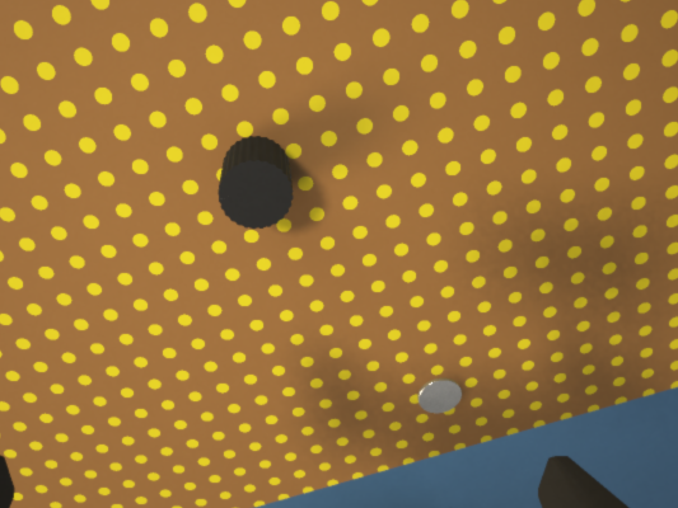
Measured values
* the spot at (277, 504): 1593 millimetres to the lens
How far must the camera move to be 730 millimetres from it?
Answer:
Going by the figure you gave, it's 863 millimetres.
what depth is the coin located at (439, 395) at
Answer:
The depth is 273 millimetres.
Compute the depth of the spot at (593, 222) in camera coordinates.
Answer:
It's 238 millimetres away.
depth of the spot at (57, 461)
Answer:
270 millimetres.
